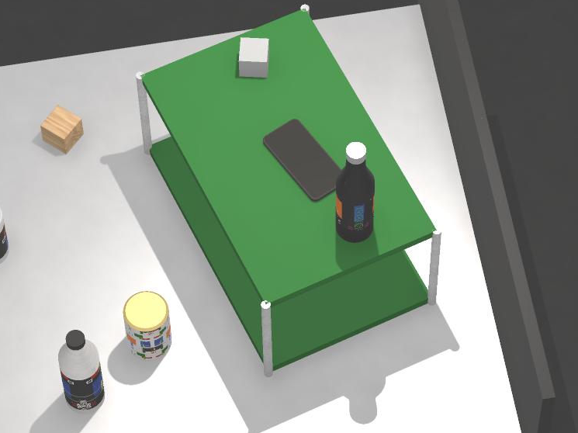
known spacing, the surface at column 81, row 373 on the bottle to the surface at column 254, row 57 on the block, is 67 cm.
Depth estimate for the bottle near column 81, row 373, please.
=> 485 cm.
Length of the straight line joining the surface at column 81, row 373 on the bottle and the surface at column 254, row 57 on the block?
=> 67 cm.
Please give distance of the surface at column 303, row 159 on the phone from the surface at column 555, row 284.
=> 137 cm.
